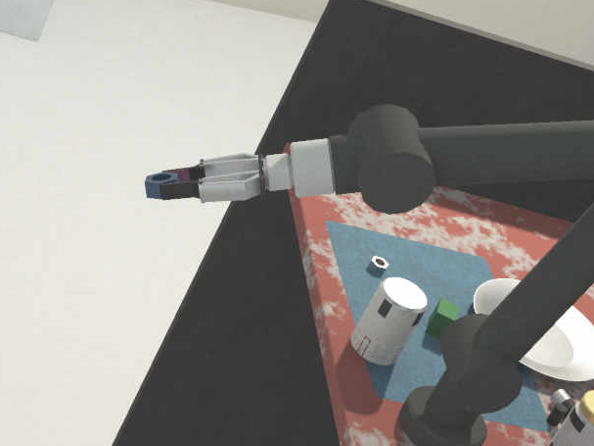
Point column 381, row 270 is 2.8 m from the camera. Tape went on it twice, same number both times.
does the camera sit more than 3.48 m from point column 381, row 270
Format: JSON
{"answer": false}

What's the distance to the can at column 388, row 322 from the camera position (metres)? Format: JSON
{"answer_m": 2.58}

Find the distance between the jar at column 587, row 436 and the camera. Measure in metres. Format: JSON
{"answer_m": 2.55}

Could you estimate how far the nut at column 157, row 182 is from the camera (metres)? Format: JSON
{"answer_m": 2.22}

